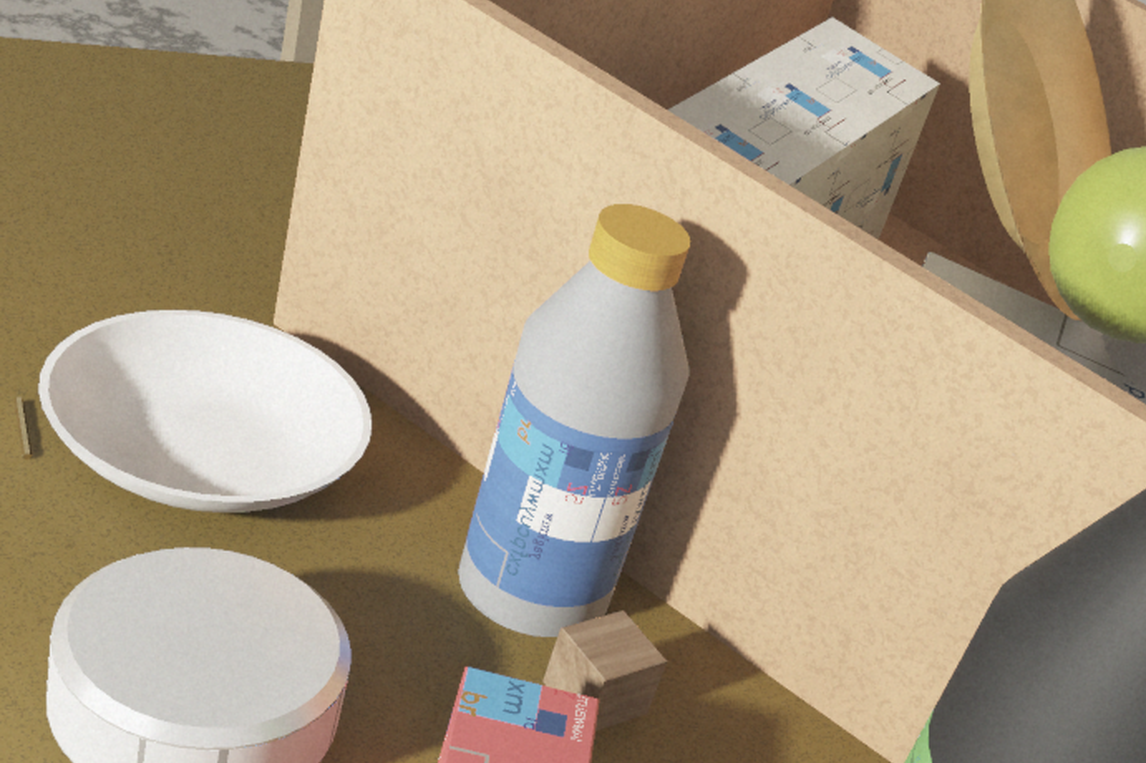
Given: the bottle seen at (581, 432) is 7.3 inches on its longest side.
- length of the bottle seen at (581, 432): 7.3 inches
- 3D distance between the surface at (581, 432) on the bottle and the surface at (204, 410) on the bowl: 8 inches
